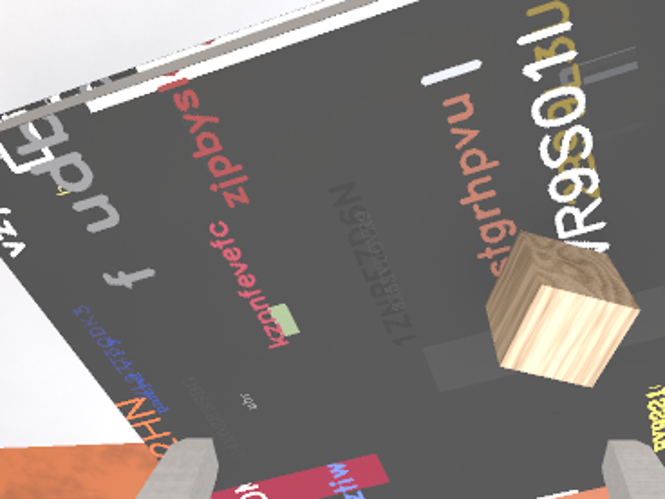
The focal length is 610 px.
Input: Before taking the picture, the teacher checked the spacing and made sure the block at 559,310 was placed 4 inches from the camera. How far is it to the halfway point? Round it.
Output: That comes to 2 inches.
